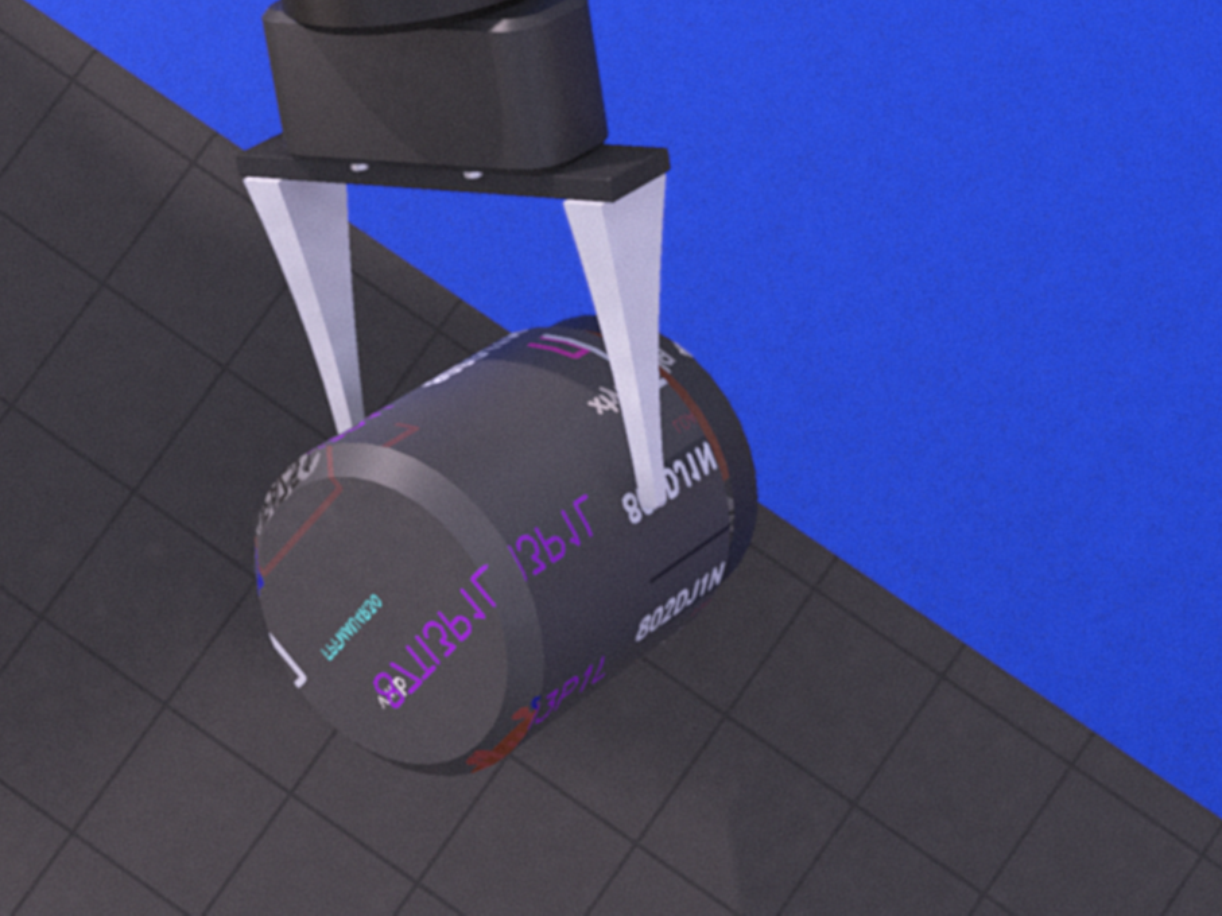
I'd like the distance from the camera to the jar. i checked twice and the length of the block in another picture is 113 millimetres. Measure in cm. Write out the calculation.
Physical size ~ 12.7 cm
Opposite edges: (295, 684), (714, 380)
Size in pixels = sqrt((714 - 295)**2 + (684 - 380)**2) = 518 px
Focal length ~ 4050 px
Distance from the camera = focal length * physical size / size in pixels = 4050 * 12.7 / 518 = 99.3 cm
